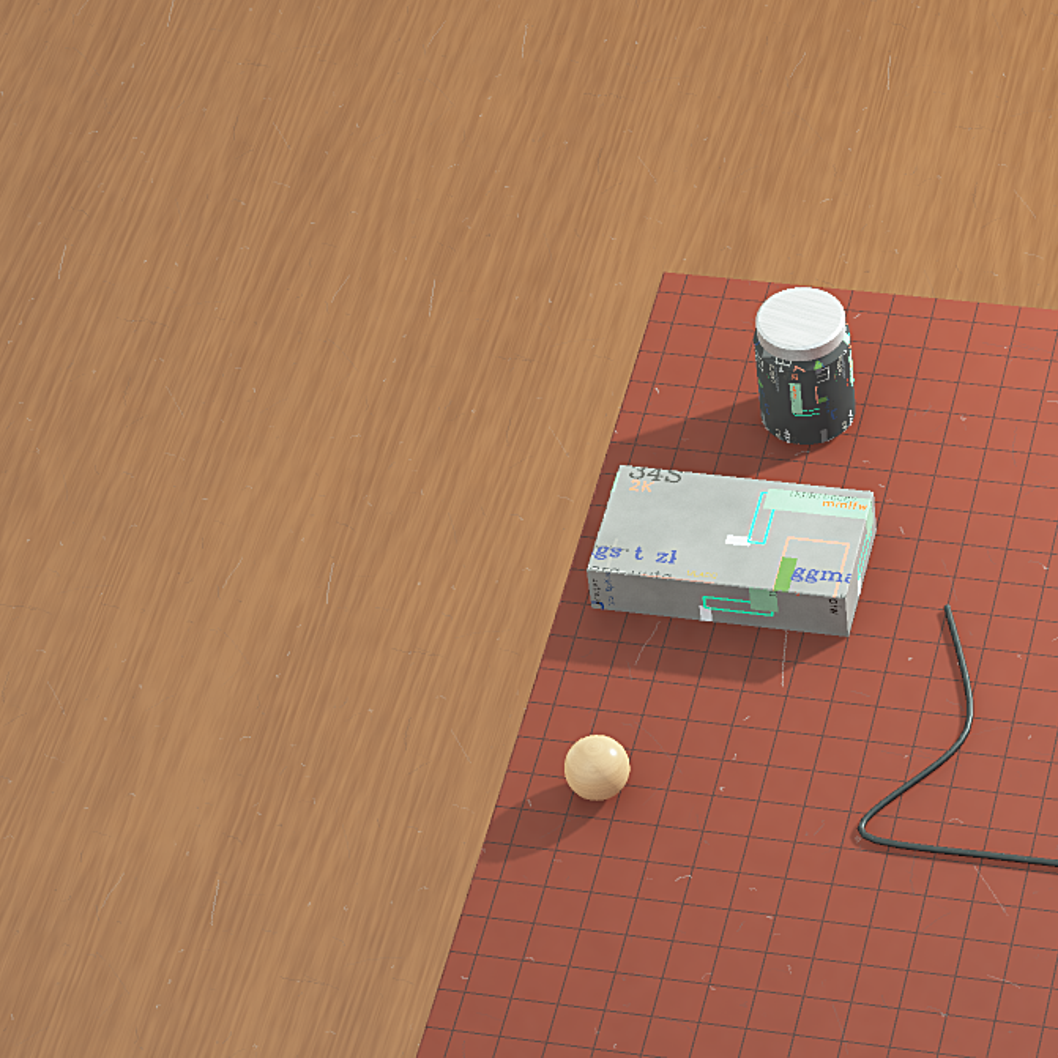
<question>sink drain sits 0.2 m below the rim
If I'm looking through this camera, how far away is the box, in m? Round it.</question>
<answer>around 3.4 m</answer>
